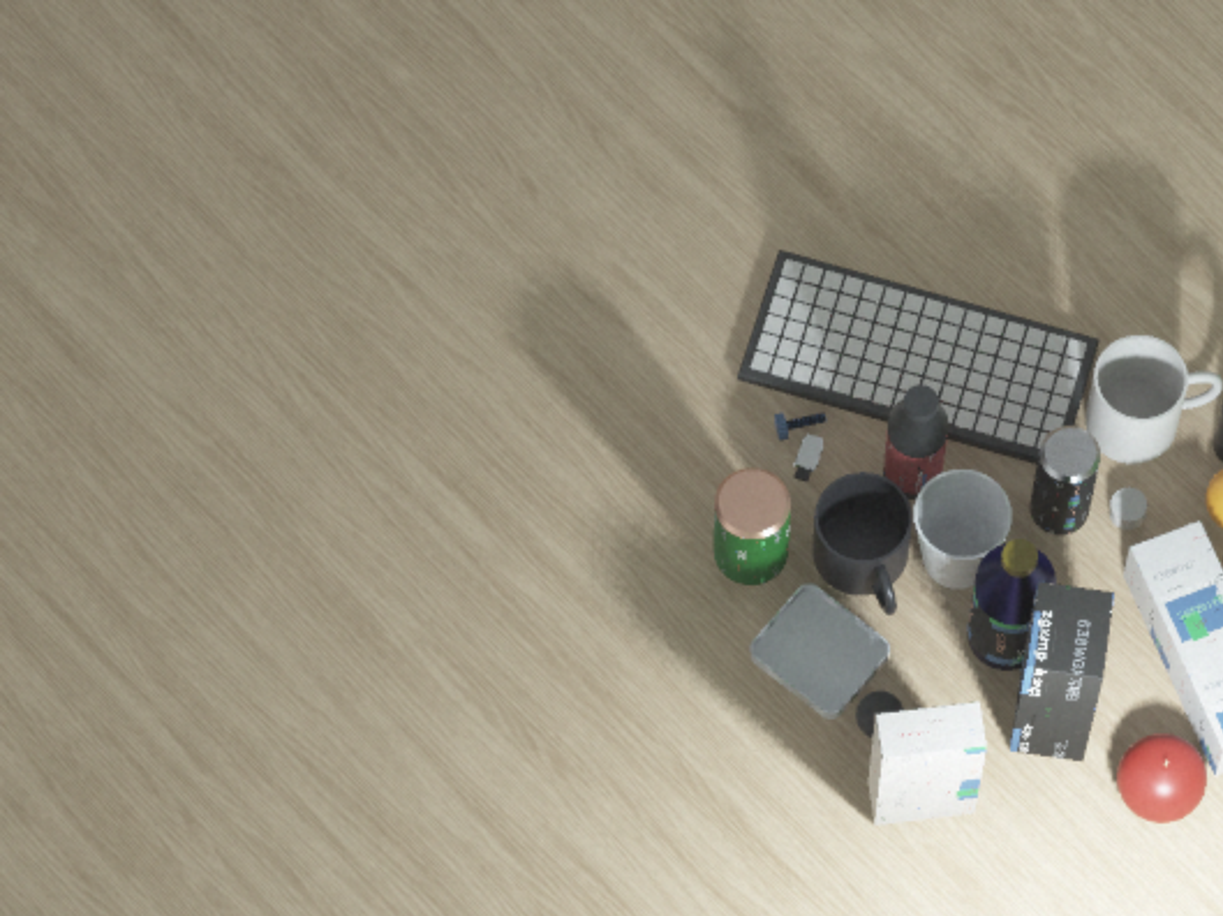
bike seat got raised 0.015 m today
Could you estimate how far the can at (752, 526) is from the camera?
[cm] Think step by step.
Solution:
True size ≈ 6.4 cm
Opposite edges: (715, 526), (789, 526)
Size in the image = 789 - 715 = 74 px
Focal length ≈ 4680 px
Distance from the camera = focal length * true size / size in the image = 4680 * 6.4 / 74 = 404.8 cm
